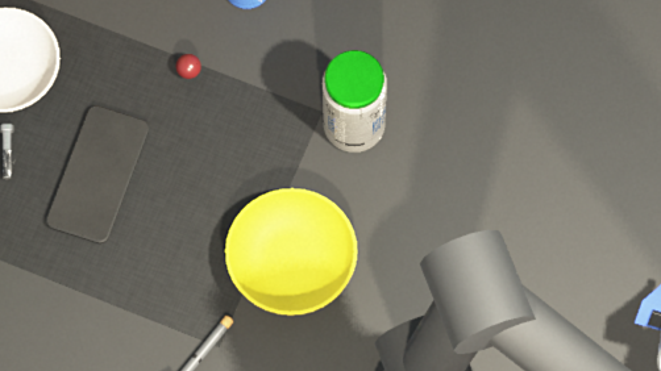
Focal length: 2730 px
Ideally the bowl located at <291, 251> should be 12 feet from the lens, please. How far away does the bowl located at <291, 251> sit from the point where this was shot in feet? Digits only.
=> 9.9
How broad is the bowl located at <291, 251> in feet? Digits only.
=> 0.5
